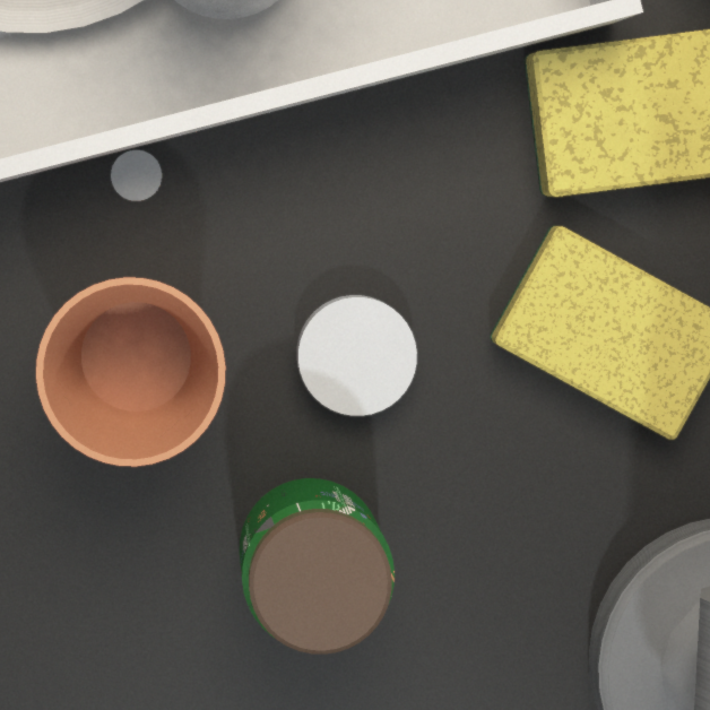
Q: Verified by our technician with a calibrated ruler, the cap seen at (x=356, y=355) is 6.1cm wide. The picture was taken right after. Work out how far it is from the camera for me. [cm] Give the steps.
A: Physical size = 6.1 cm (as stated)
Edge pixels: (313, 312), (398, 397)
Size in the image = √((398 - 313)² + (397 - 312)²) = 120 px
Focal length ≈ 2310 px
Depth = focal length · physical size / size in the image = 2310 · 6.1 / 120 = 117.4 cm
